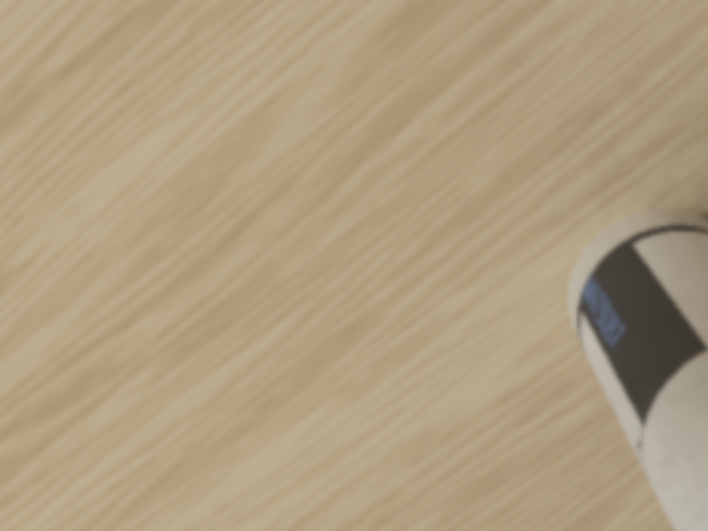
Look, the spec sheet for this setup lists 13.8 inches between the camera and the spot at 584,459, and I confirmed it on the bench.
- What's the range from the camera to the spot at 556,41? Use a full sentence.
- Relative to the camera, the spot at 556,41 sits at a depth of 12.1 inches.
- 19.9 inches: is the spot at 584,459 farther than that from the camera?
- No.
